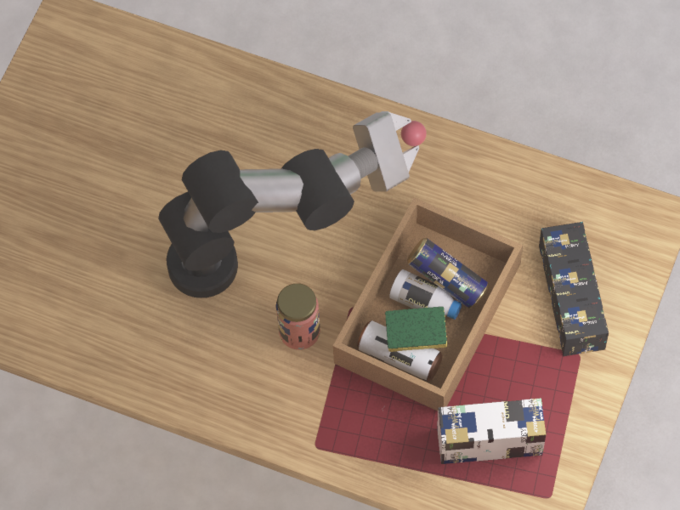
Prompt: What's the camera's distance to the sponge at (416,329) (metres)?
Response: around 3.71 m

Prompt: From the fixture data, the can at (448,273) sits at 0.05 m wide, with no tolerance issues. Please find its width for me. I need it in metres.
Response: 0.05 m

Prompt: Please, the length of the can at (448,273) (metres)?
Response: around 0.13 m

